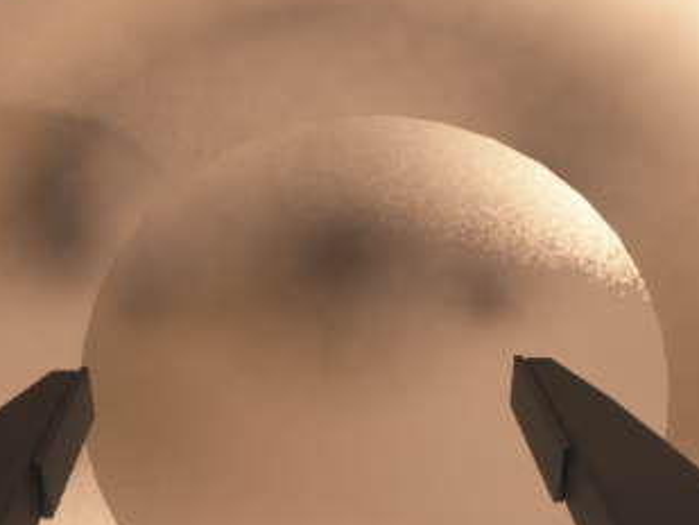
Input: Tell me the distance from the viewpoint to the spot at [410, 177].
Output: The spot at [410, 177] is at a depth of 15.8 cm.
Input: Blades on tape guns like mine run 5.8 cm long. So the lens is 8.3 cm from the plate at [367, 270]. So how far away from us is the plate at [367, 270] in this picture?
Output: Measured from the camera, the plate at [367, 270] is 8.3 cm away.
